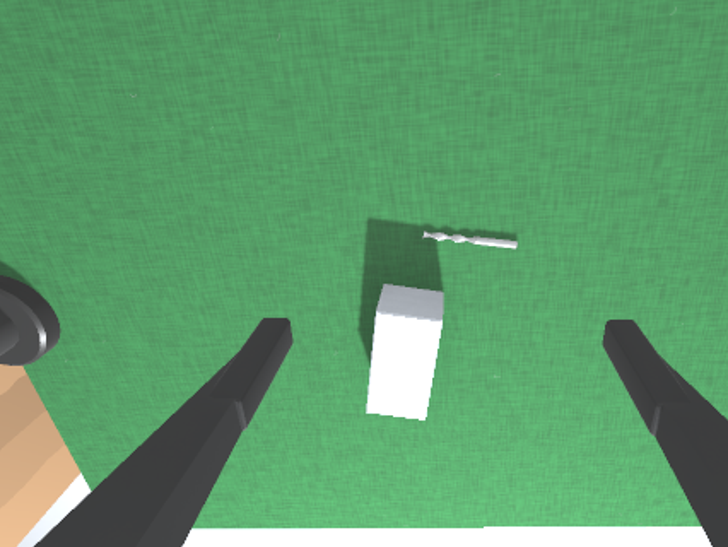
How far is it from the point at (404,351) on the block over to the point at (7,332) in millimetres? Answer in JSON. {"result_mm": 356}
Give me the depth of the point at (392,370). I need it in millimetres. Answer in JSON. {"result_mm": 390}
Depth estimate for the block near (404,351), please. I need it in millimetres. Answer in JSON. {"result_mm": 379}
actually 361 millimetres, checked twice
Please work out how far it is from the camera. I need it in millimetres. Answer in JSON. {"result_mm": 361}
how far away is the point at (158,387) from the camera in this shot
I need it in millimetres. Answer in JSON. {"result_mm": 485}
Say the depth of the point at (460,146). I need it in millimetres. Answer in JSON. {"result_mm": 329}
